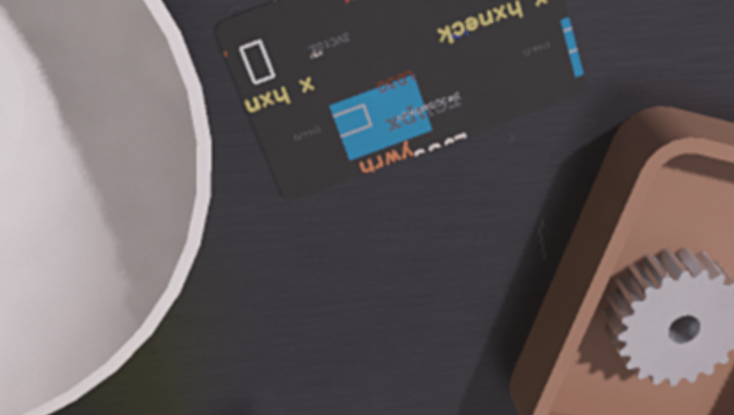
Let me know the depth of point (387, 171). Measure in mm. approximately 314 millimeters
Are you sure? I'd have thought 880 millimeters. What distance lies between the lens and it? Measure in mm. approximately 314 millimeters
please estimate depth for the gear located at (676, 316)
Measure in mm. approximately 331 millimeters
